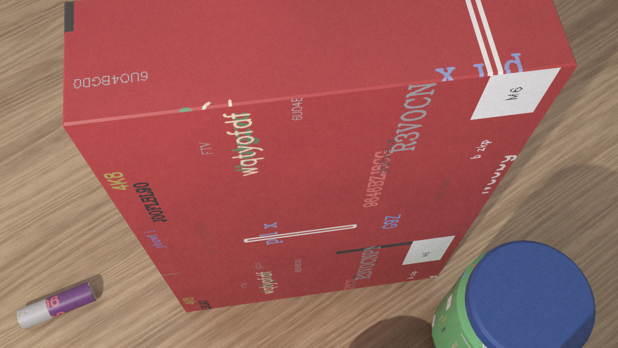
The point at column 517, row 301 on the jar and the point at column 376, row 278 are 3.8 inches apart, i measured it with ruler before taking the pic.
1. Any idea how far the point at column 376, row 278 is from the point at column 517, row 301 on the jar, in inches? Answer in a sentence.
The segment joining the point at column 517, row 301 on the jar and the point at column 376, row 278 has a length of 3.8 inches.
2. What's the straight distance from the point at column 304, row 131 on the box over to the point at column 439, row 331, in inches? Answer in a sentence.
Between the point at column 304, row 131 on the box and the point at column 439, row 331, the distance is 7.7 inches.
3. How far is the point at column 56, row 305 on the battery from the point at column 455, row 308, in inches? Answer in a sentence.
The Euclidean distance from the point at column 56, row 305 on the battery to the point at column 455, row 308 measures 8.8 inches.
